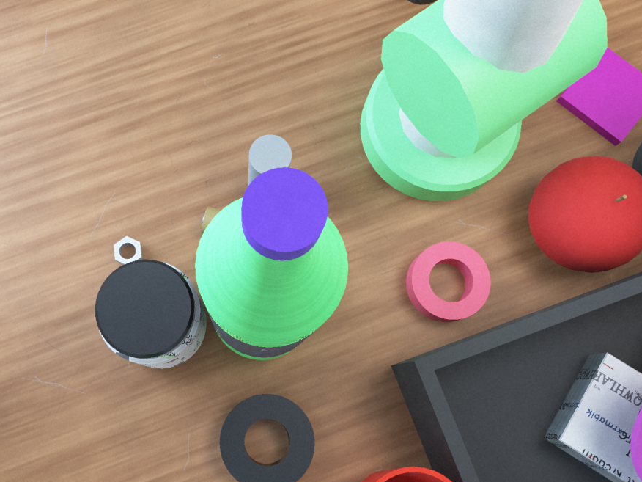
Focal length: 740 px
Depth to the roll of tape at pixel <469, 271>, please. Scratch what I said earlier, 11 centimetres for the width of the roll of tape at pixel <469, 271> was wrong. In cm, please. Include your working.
Physical size ~ 6.1 cm
Edges: (408, 295), (487, 268)
Apparent size = sqrt((487 - 408)**2 + (295 - 268)**2) = 83 px
Distance = focal length * physical size / apparent size = 740 * 6.1 / 83 = 54.4 cm
